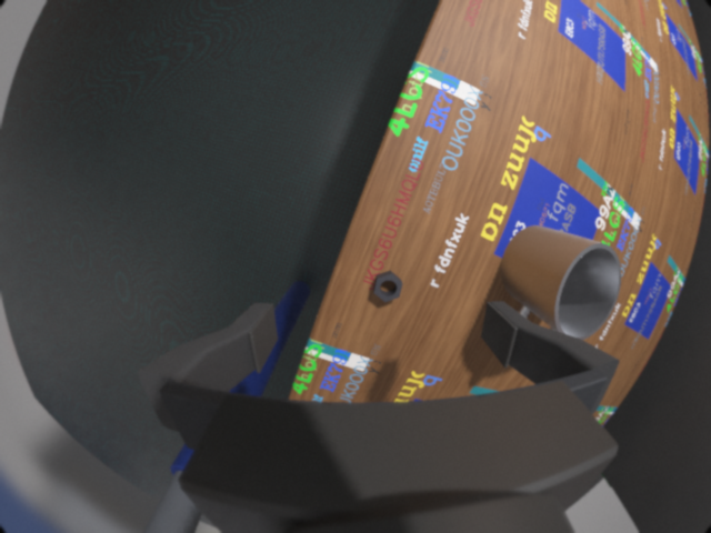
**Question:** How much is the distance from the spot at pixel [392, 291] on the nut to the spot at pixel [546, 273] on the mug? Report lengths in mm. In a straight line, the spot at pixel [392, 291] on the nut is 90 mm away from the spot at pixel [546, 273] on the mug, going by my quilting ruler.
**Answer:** 90 mm

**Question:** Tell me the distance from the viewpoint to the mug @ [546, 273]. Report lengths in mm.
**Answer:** About 115 mm

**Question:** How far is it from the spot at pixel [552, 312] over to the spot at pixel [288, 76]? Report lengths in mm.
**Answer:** About 972 mm

